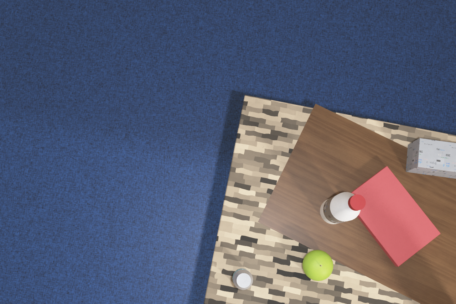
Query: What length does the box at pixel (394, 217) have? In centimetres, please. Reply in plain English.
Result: The true length of the box at pixel (394, 217), not its pixel size, is 19.5 centimeters.
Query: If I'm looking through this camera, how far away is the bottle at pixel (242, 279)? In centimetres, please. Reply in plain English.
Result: The z-distance from the camera to the bottle at pixel (242, 279) is 110.8 centimeters.
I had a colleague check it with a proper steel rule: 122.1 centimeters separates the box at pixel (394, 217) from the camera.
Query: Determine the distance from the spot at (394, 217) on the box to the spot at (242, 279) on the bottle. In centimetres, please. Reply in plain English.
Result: As the crow flies, the spot at (394, 217) on the box to the spot at (242, 279) on the bottle is 38.5 centimeters.
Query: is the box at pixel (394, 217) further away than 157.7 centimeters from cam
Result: No.
